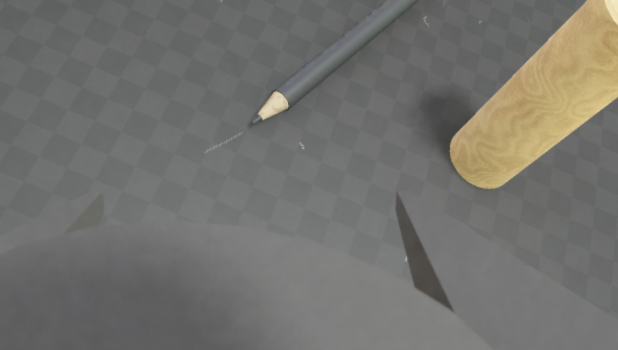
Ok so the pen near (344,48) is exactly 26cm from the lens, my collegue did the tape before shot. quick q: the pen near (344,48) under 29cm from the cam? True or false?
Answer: true
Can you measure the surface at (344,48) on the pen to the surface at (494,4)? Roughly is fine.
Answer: 9cm
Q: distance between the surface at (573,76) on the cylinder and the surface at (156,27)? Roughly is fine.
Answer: 15cm
